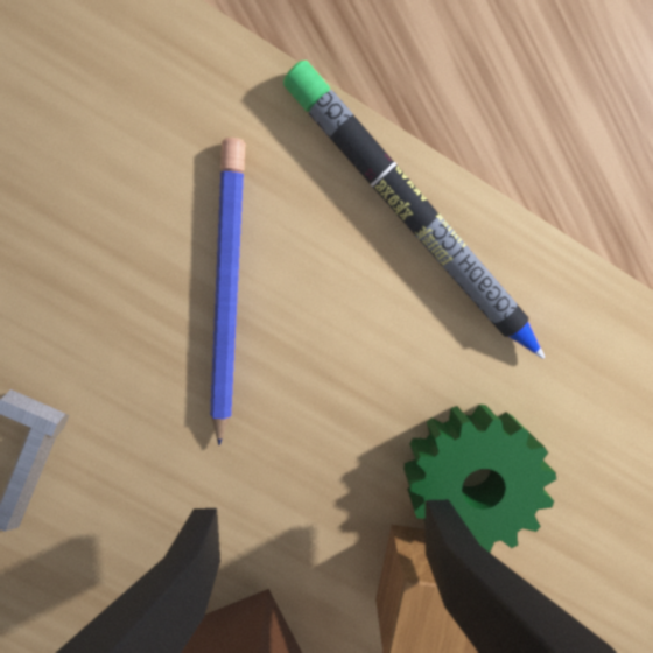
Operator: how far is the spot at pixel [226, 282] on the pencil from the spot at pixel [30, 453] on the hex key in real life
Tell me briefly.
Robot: Looks like 87 millimeters.
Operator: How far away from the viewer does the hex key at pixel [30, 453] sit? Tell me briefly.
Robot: Roughly 168 millimeters from the viewpoint.
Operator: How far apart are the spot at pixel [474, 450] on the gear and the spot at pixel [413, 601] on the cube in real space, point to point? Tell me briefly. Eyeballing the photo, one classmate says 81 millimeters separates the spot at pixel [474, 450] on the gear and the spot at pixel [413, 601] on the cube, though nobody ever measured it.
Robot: Close to 48 millimeters.
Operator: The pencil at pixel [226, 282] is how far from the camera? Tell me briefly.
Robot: Close to 160 millimeters.
